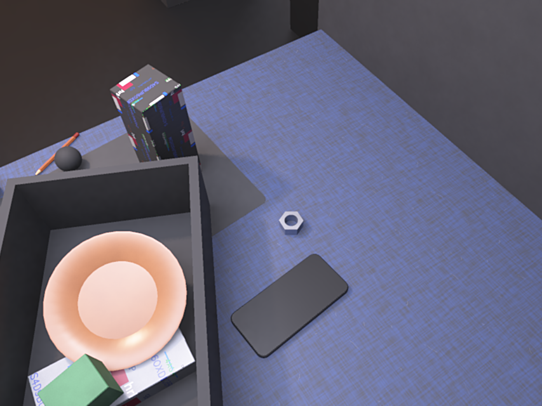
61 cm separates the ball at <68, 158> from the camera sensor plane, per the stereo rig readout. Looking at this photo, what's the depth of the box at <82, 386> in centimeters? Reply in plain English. Depth: 40.9 cm.
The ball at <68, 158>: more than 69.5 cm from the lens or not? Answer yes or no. no
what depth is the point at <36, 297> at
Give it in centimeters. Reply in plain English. 52.3 cm from the camera.
